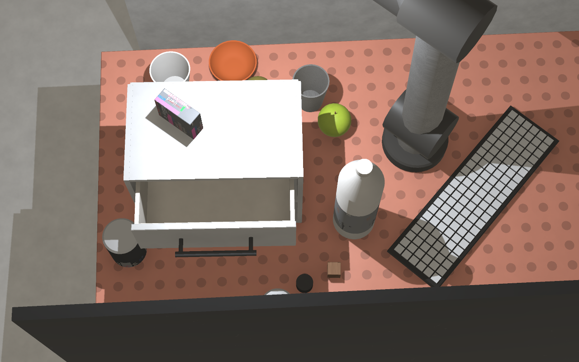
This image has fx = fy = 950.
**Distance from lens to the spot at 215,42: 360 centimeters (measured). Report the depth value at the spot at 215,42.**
It's 360 centimeters away.

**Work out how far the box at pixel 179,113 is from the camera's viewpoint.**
Depth: 216 centimeters.

